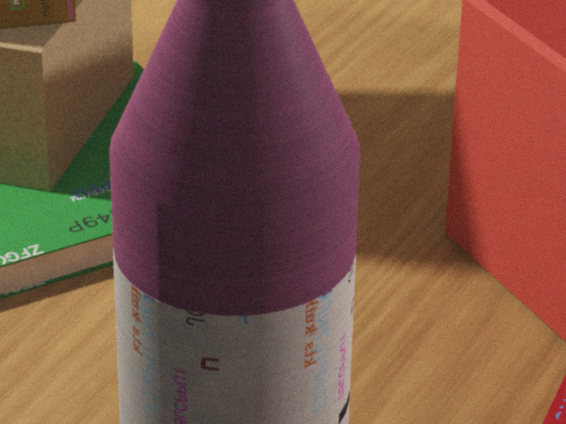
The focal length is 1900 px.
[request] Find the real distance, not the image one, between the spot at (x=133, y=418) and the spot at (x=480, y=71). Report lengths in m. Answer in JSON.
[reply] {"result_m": 0.27}
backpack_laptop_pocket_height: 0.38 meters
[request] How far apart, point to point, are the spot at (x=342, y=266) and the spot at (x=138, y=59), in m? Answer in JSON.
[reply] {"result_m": 0.45}
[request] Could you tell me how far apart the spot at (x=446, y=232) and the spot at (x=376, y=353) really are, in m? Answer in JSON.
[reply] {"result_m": 0.1}
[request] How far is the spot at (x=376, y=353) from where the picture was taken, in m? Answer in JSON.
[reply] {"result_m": 0.8}
